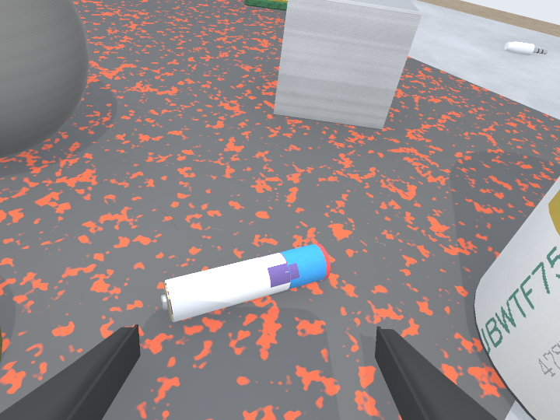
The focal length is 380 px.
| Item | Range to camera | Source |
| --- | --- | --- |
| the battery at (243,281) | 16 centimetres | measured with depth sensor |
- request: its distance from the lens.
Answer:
It's 16 centimetres away.
